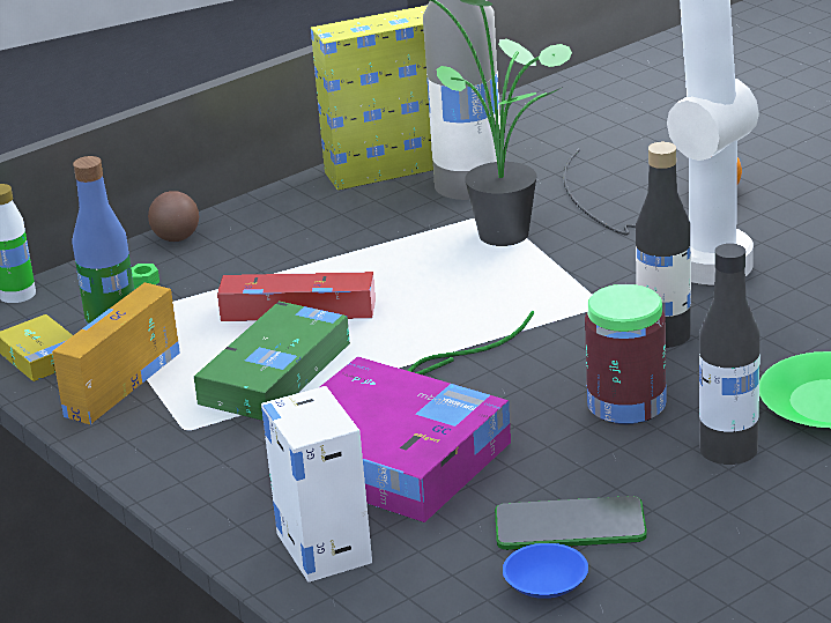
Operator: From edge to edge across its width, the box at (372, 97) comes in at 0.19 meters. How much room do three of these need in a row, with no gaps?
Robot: 0.57 meters
